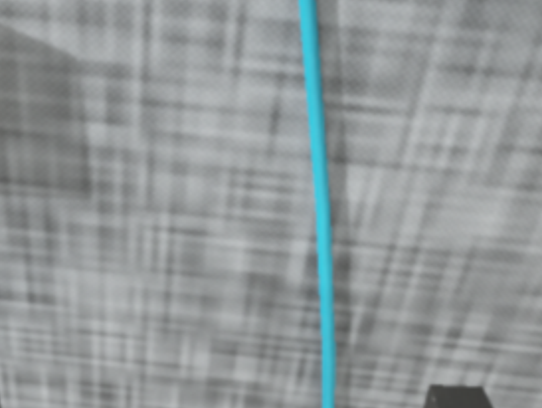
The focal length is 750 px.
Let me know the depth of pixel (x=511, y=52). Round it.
14 cm
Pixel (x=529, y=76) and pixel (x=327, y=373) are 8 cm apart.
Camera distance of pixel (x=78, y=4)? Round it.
13 cm
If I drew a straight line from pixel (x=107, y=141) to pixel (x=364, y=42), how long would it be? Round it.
5 cm
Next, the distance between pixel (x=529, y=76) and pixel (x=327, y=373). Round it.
8 cm
